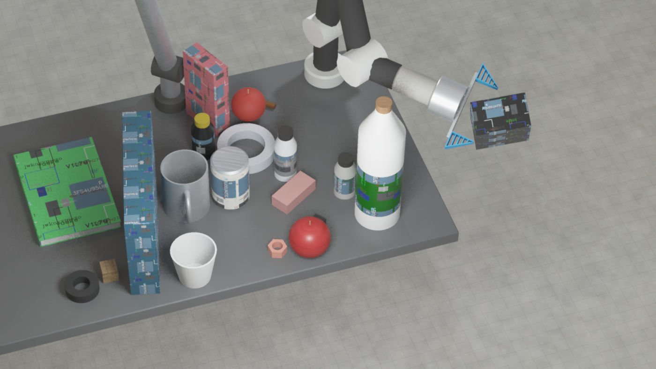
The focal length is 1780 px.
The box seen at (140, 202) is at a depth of 3.2 meters.
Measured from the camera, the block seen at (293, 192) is 3.5 meters away.
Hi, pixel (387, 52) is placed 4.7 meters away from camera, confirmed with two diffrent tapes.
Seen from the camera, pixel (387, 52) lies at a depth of 4.7 meters.
